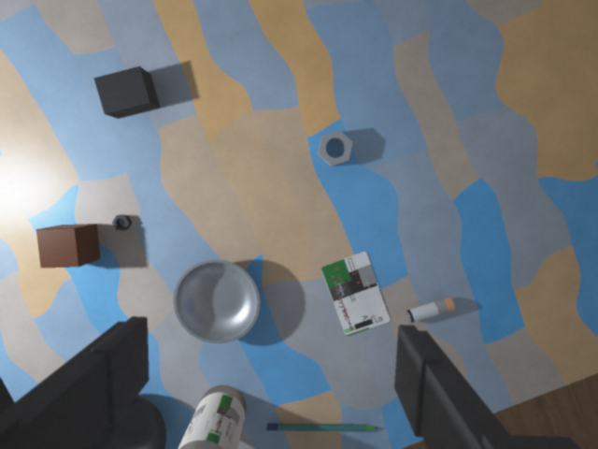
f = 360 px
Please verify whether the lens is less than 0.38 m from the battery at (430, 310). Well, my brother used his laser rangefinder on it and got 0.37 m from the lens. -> yes
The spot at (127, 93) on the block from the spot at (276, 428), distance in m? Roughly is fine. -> 0.37 m
